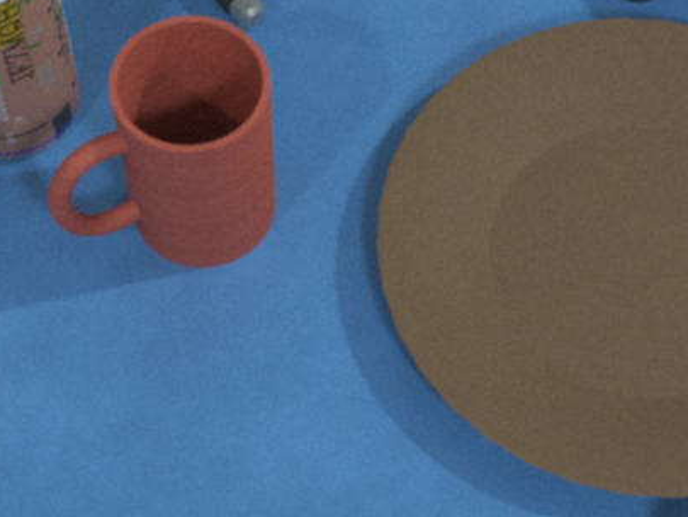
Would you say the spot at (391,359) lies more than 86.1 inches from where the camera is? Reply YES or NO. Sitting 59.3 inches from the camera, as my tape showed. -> NO
